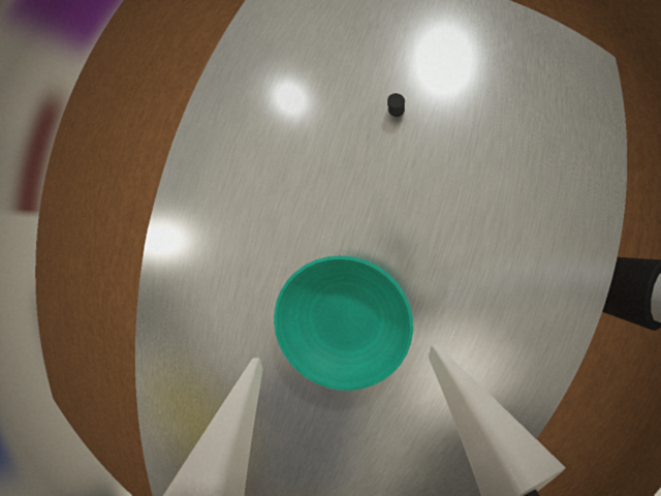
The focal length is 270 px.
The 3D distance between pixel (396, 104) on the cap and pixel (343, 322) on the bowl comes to 8.4 inches.
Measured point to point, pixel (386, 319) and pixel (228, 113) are 11.7 inches apart.
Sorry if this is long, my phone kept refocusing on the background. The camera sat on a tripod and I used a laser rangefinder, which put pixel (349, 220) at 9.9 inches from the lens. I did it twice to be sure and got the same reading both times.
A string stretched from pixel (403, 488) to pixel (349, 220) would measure 13.6 inches.
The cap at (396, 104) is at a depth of 8.6 inches.
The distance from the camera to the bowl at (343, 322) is 9.8 inches.
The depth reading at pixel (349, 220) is 9.9 inches.
